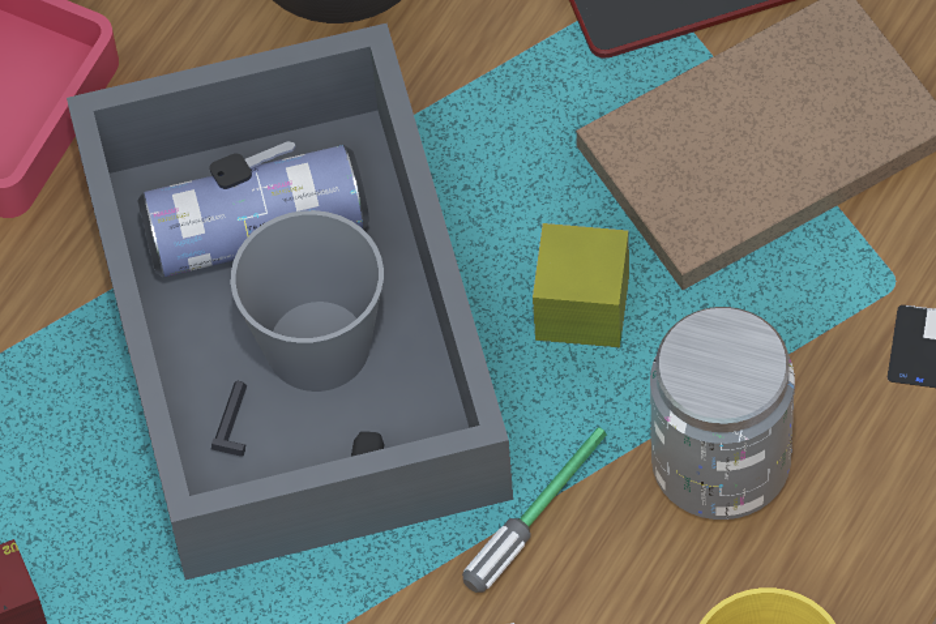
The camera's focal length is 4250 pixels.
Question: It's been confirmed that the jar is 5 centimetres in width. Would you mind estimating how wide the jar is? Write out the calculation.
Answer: Actual size ≈ 5.0 cm (your figure)
Answer: 5.0 cm
